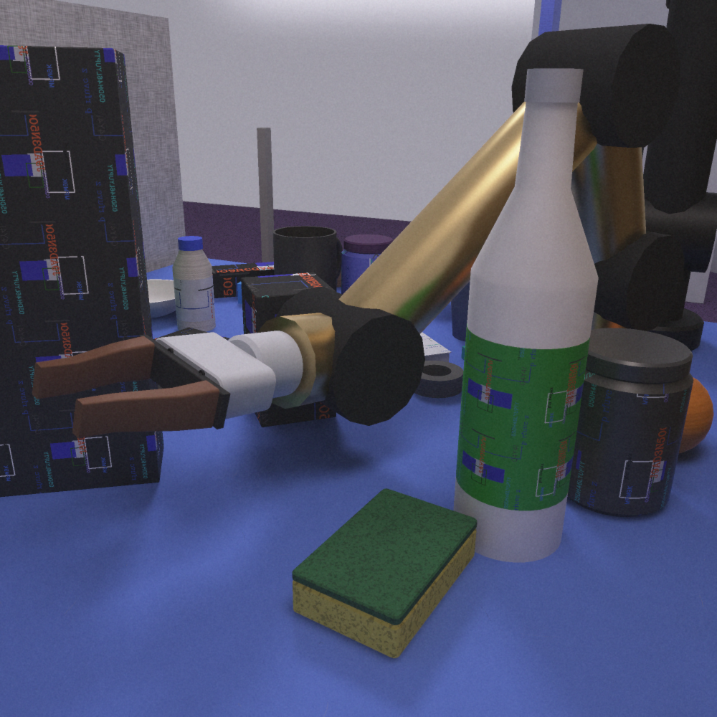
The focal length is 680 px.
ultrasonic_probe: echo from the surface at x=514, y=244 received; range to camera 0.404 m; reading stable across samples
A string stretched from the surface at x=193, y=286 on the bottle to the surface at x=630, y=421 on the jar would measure 0.587 m.
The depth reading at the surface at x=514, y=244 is 0.404 m.
